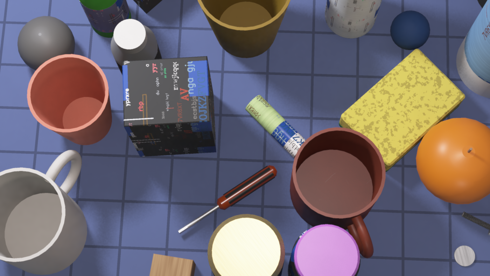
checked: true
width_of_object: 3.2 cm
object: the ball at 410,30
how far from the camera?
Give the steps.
Physical span ≈ 3.2 cm (given)
Endpoints: (396, 44), (424, 16)
Span in the image = sqrt((424 - 396)^2 + (44 - 16)^2) = 40 px
Focal length ≈ 930 px
Distance from the camera = focal length * physical span / span in the image = 930 * 3.2 / 40 = 74.4 cm
